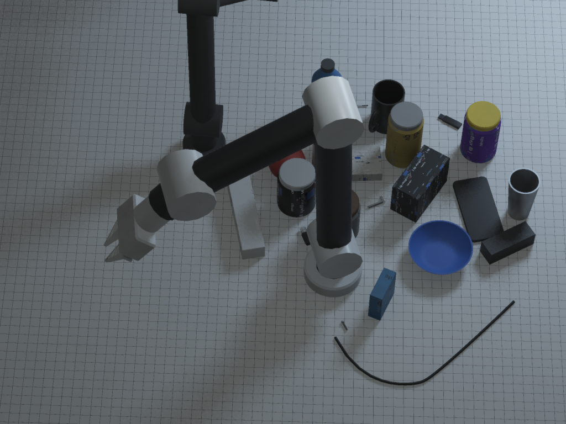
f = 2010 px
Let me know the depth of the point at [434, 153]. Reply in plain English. It's roughly 4.25 m from the lens.
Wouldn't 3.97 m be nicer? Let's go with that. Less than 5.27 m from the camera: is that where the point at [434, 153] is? yes
